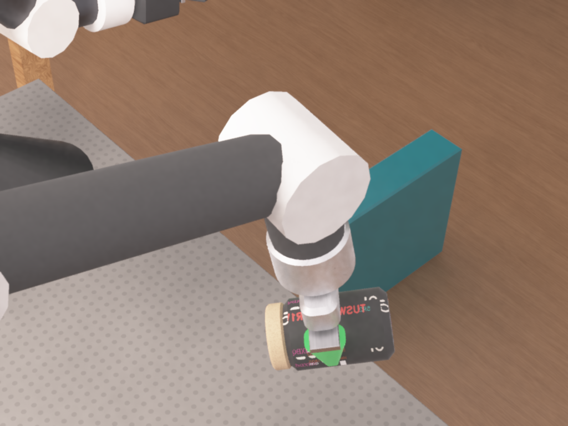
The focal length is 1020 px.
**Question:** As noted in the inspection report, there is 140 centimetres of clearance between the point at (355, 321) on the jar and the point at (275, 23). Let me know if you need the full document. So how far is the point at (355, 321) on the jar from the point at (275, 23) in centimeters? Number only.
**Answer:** 140

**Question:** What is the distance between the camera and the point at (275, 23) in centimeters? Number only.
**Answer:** 194.6

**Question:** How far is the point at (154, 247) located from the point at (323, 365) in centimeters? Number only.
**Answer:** 20

